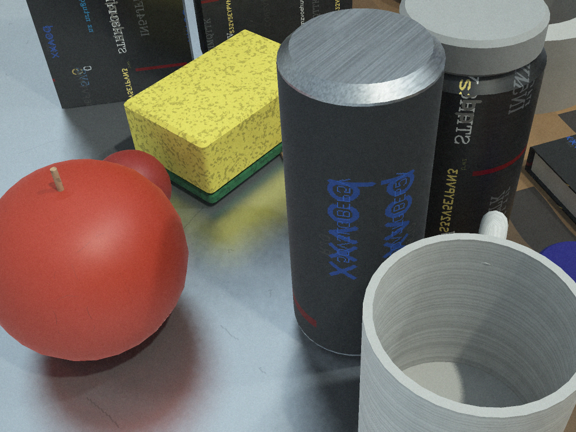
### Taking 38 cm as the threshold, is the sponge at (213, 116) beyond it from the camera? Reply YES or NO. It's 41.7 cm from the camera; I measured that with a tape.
YES

